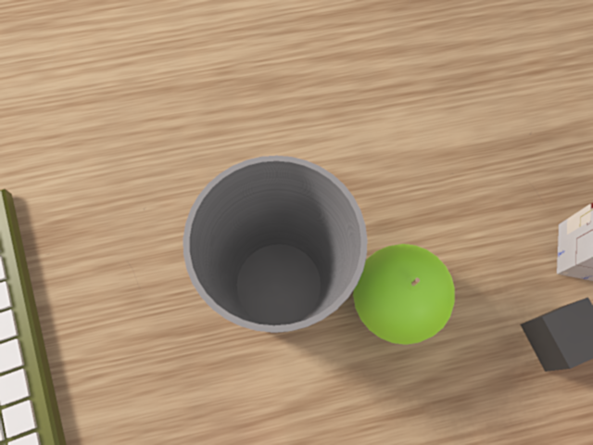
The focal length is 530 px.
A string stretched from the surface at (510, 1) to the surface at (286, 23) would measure 18.4 centimetres.
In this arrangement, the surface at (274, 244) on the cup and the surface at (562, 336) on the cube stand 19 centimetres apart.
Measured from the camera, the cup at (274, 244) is 36.9 centimetres away.
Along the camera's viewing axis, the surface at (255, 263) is 36.5 centimetres out.
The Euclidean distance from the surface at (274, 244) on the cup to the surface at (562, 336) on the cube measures 19 centimetres.
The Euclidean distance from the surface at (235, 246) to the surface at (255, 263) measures 3.3 centimetres.
